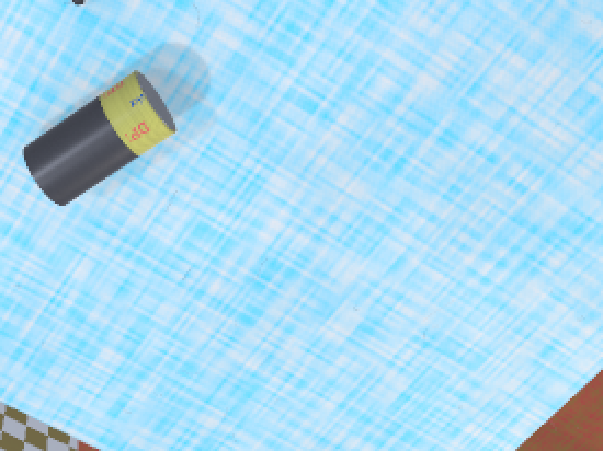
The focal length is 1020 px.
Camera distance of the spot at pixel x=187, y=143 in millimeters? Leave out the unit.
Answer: 385
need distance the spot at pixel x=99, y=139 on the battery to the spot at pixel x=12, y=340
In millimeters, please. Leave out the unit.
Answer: 111
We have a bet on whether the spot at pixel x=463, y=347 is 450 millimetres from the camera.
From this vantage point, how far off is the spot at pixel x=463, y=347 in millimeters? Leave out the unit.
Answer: 448
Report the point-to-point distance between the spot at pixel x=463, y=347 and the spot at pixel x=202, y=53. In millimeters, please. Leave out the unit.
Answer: 171
